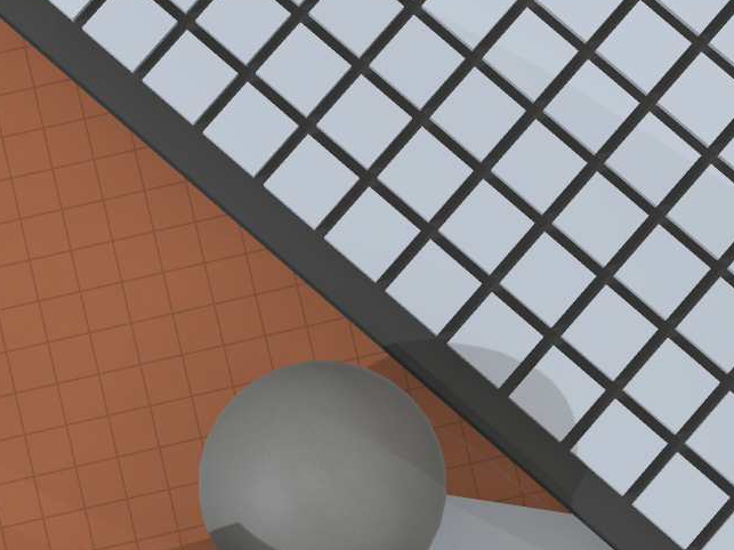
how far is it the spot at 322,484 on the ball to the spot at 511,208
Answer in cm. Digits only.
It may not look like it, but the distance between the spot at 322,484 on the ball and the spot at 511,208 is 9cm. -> 9
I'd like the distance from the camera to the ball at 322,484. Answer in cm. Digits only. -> 60.9
